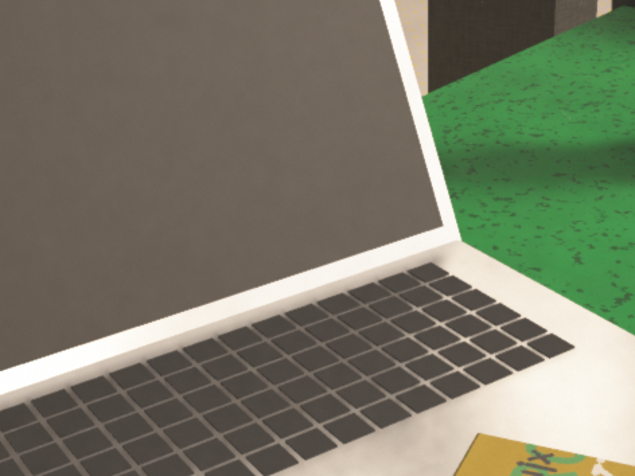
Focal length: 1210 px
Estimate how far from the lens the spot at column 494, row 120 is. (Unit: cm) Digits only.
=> 88.2
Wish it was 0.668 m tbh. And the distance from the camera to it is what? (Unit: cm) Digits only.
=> 88.2
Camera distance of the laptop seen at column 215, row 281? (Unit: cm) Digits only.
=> 60.3
